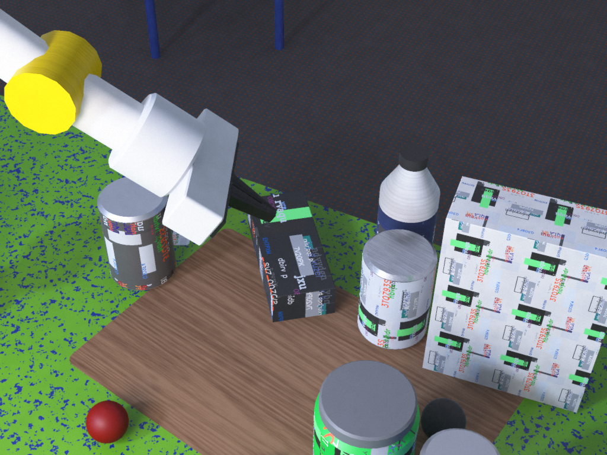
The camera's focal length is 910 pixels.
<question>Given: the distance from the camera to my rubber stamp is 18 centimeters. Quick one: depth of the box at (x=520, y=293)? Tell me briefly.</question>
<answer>Roughly 81.8 centimeters.</answer>
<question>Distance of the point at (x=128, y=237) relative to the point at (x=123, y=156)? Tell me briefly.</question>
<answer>Straight line: 23.1 centimeters.</answer>
